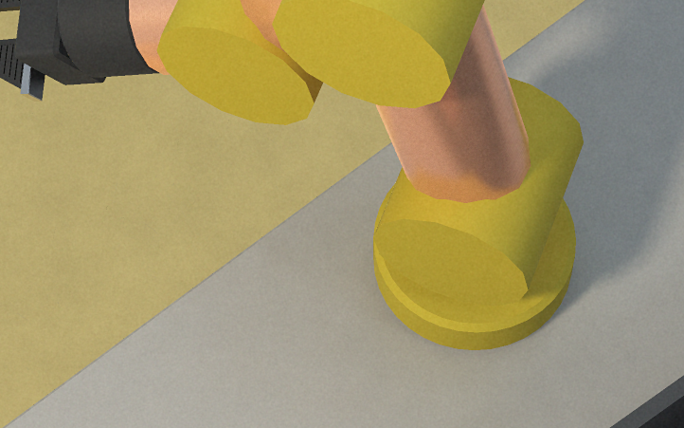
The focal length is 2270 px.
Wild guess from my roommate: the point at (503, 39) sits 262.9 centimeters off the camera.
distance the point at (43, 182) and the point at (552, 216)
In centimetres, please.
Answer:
Straight line: 108.3 centimeters.
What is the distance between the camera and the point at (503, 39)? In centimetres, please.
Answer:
Depth: 235.9 centimeters.
